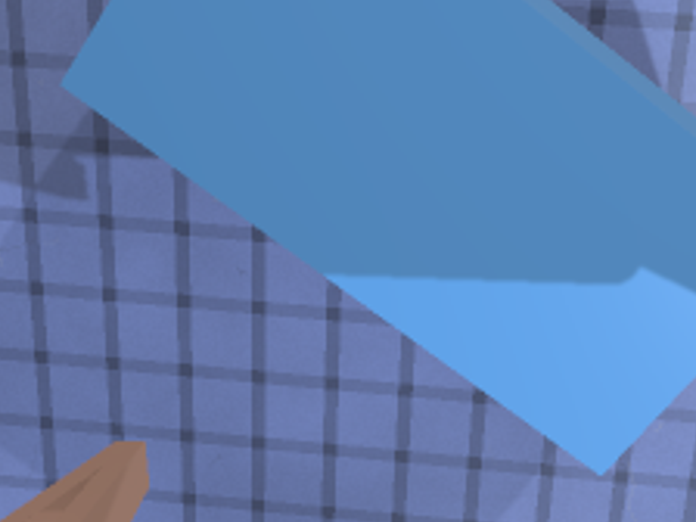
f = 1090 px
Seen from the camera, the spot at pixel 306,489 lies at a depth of 9.5 inches.
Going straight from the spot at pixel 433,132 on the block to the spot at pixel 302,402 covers 3.4 inches.
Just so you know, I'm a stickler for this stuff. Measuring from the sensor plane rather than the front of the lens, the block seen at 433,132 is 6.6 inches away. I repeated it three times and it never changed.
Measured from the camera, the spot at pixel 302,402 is 9.2 inches away.
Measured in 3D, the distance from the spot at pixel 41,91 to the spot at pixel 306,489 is 3.9 inches.
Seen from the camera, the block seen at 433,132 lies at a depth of 6.6 inches.
